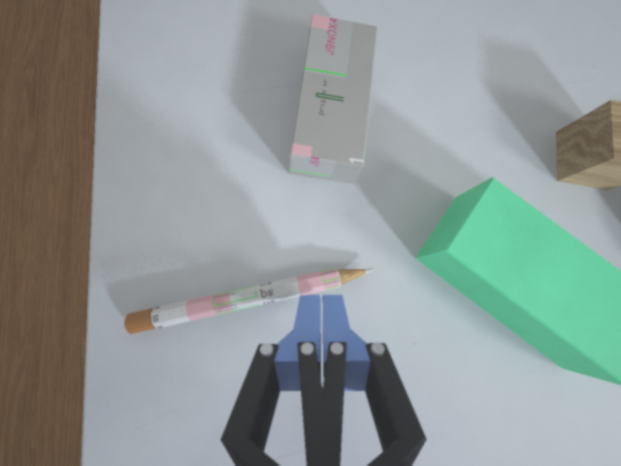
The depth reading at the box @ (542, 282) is 0.143 metres.
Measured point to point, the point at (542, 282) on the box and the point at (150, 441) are 0.203 metres apart.
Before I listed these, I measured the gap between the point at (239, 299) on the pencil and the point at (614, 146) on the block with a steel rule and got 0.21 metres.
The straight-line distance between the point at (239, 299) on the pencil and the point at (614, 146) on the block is 0.21 metres.
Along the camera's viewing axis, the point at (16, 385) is 0.866 metres out.
